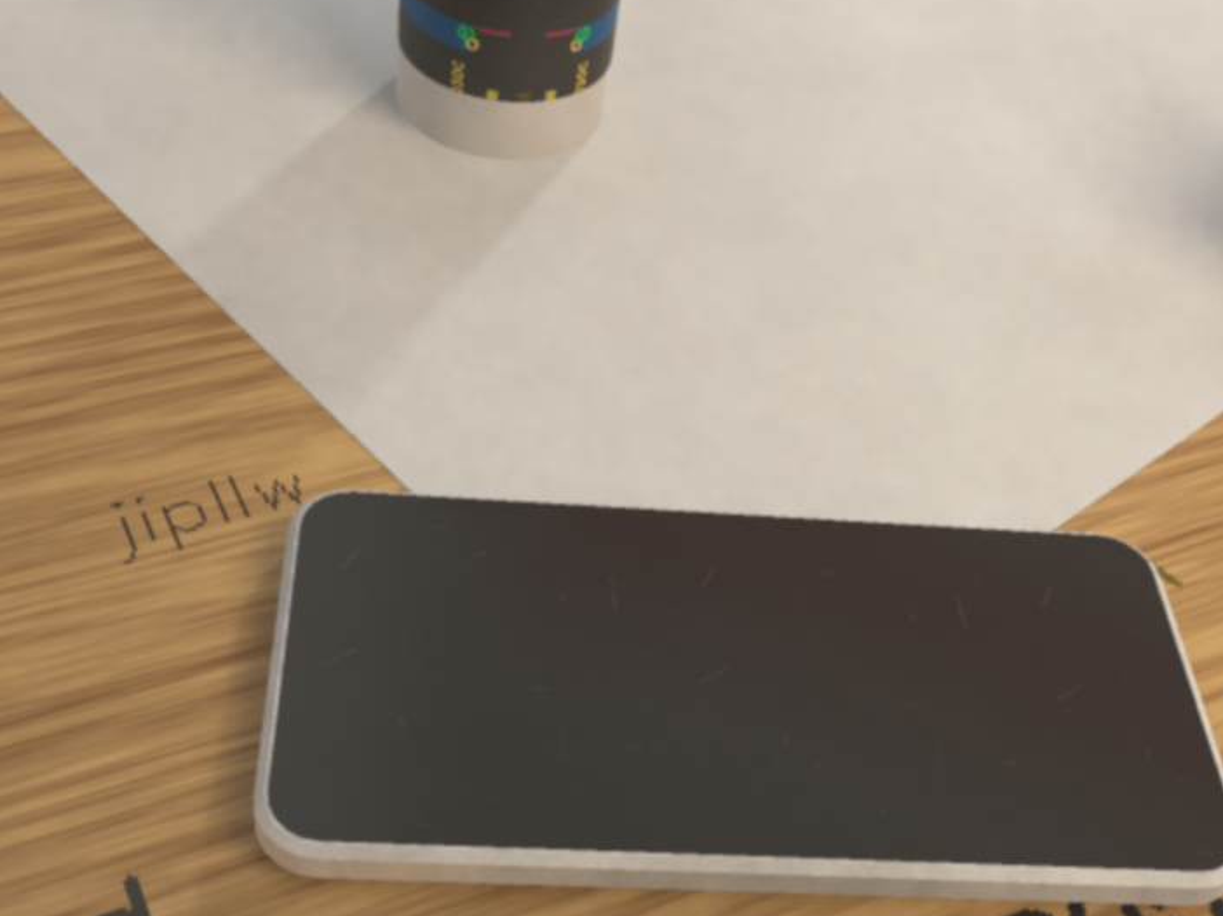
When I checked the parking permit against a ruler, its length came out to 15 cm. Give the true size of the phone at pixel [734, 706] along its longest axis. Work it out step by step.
Distance ≈ 28.4 cm
Opposite edges: (269, 681), (1204, 711)
Span in the image = √((1204 - 269)² + (711 - 681)²) = 935 px
Focal length ≈ 1770 px
Physical span = distance · span in the image / focal length = 28.4 · 935 / 1770 = 15.0 cm
